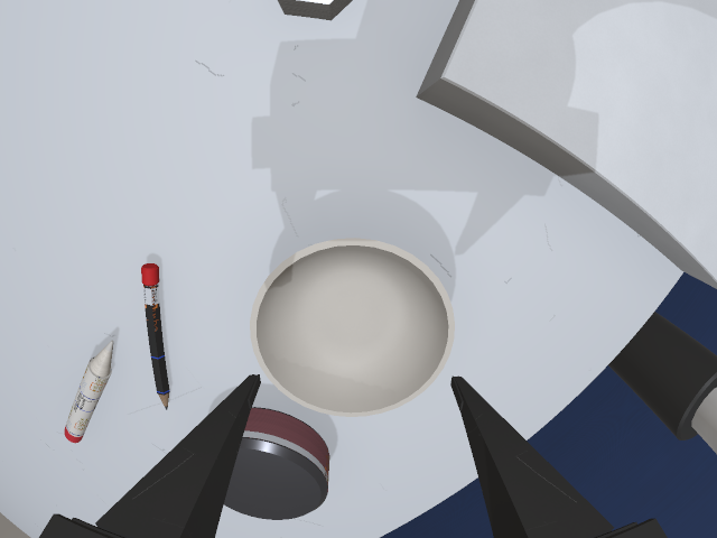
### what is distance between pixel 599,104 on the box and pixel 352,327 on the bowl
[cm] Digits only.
15.3

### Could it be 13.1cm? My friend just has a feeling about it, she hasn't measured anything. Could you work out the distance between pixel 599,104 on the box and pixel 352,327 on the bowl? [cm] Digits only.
15.3

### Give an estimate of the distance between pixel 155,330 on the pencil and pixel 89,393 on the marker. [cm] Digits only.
8.5

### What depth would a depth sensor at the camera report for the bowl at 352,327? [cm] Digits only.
18

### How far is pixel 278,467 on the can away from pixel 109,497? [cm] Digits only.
25.7

